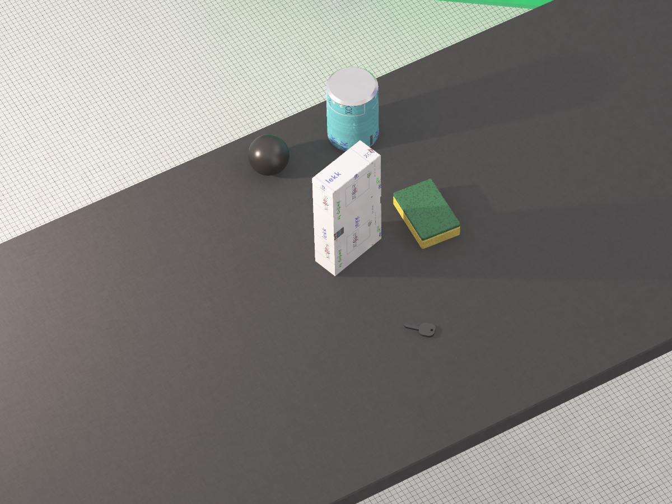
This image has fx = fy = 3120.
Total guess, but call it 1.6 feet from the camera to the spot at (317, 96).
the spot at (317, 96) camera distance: 18.1 feet
